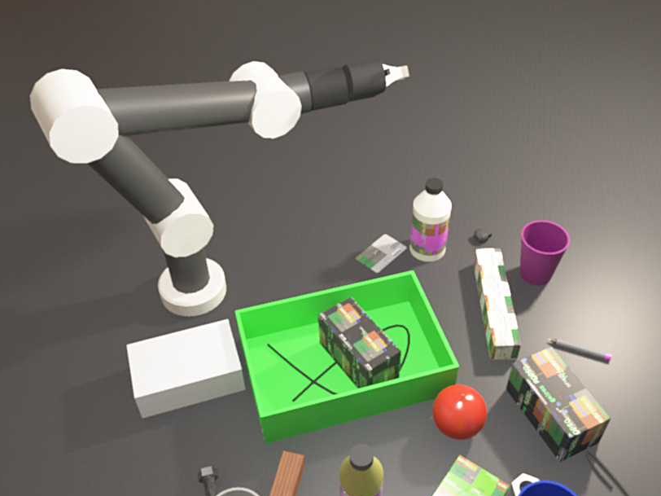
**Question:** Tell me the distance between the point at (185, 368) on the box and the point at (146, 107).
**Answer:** 15.4 inches

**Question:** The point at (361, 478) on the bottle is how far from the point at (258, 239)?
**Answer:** 23.2 inches

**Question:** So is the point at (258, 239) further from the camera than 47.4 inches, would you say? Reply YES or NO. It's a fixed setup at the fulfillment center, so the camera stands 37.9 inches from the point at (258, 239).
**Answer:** NO

